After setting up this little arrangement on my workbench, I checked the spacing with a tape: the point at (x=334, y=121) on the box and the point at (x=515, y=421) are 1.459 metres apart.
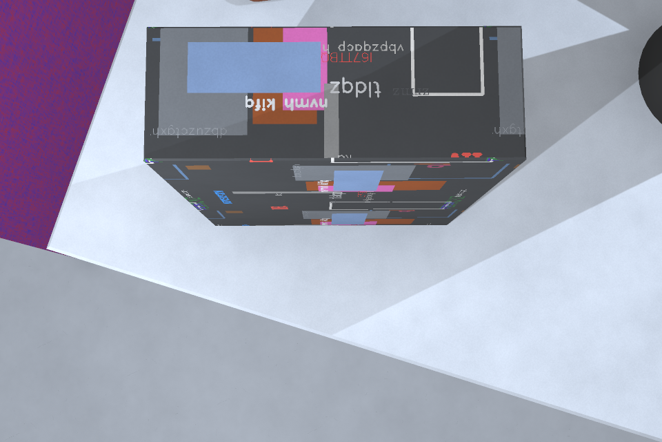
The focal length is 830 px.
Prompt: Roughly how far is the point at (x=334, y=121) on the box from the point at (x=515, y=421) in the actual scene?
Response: 1.459 metres

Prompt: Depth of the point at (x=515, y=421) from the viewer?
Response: Depth: 1.738 metres.

